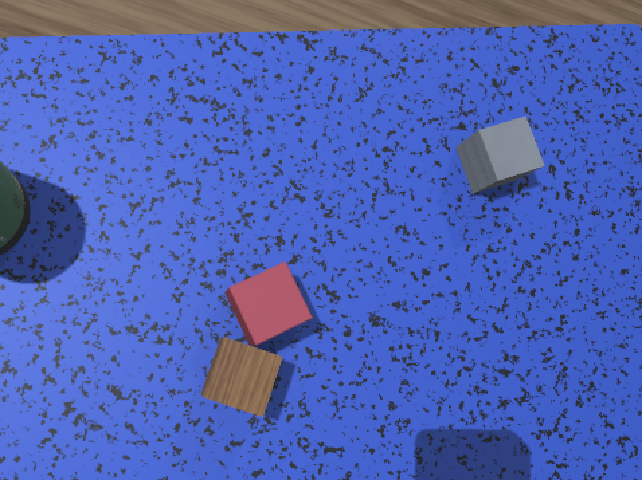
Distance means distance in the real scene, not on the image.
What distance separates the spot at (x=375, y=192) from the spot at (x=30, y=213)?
9 inches
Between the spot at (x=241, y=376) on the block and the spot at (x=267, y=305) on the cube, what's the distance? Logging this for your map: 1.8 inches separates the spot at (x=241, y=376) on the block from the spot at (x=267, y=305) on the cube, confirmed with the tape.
1.8 inches
